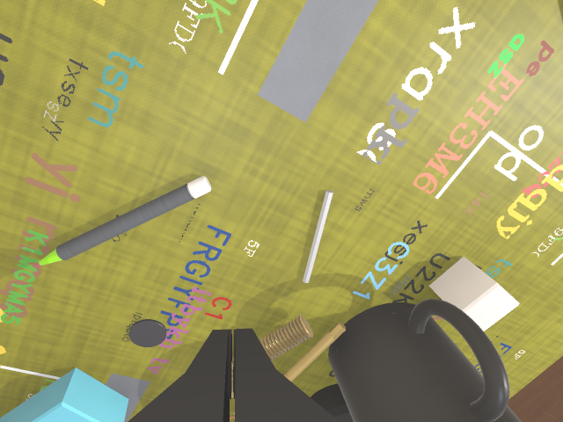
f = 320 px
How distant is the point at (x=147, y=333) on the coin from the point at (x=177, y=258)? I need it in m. 0.062 m
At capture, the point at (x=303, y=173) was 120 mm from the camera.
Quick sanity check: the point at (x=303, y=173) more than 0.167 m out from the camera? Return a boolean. false
